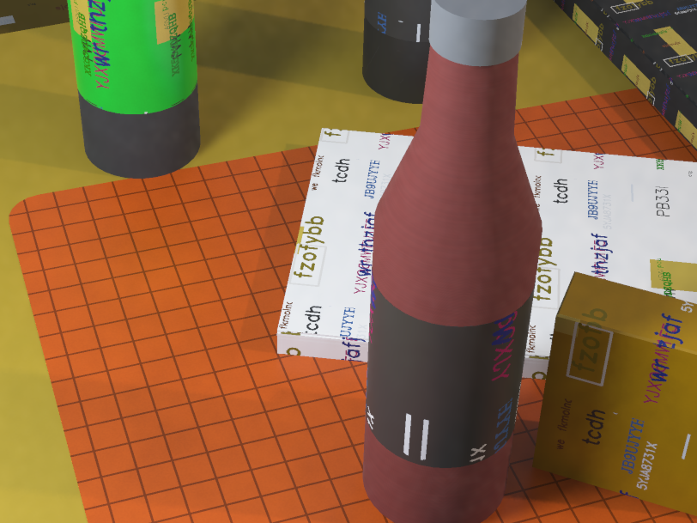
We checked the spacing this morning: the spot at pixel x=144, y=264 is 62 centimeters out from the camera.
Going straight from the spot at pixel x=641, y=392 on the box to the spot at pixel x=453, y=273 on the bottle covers 10 centimeters.
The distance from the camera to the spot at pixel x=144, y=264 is 62 centimeters.
